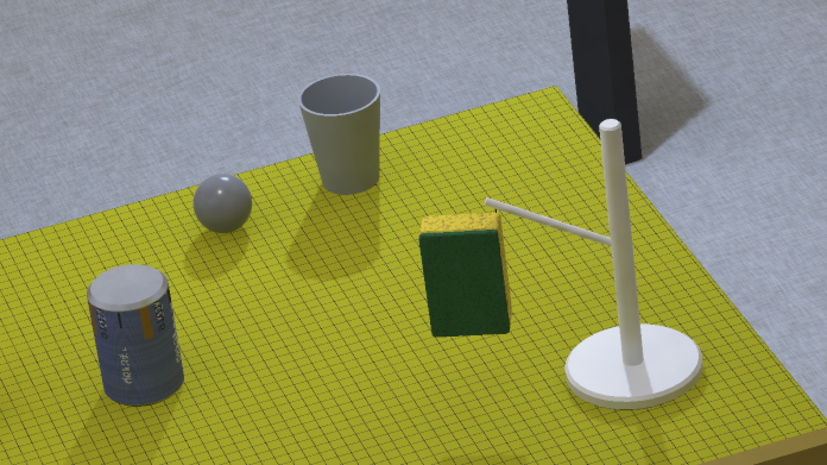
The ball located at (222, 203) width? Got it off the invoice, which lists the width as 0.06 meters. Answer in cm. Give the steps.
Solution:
True size ≈ 6.0 cm (your figure)
There's nothing to calculate: the width is 6.0 cm.
